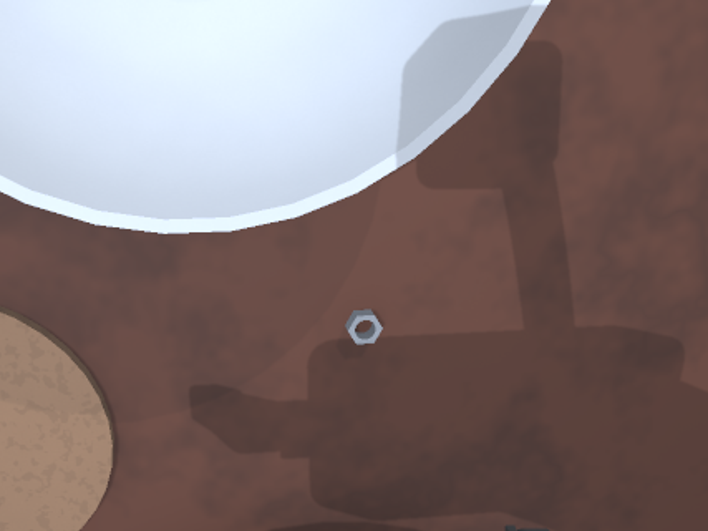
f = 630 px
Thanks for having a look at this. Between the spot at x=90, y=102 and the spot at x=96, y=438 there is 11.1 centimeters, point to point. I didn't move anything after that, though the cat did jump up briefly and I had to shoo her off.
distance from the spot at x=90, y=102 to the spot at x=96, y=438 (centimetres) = 11.1
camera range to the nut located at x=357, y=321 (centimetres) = 20.7
